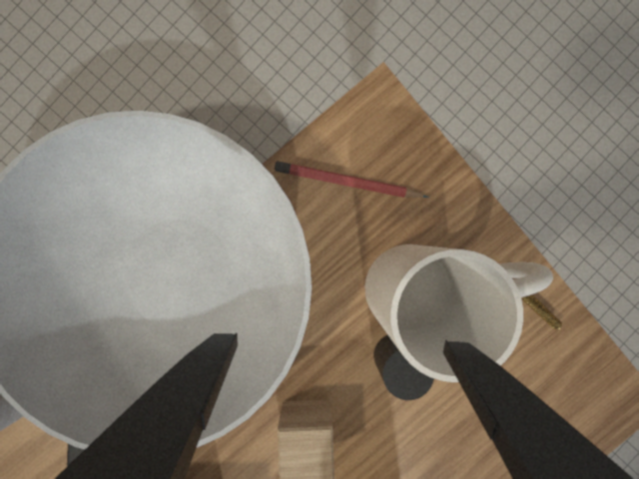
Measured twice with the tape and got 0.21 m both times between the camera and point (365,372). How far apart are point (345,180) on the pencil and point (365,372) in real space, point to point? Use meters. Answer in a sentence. The distance from point (345,180) on the pencil to point (365,372) is 0.129 m.
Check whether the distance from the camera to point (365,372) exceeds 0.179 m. Yes.
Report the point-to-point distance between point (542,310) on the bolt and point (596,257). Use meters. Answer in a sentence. A straight line from point (542,310) on the bolt to point (596,257) would be 0.055 m long.
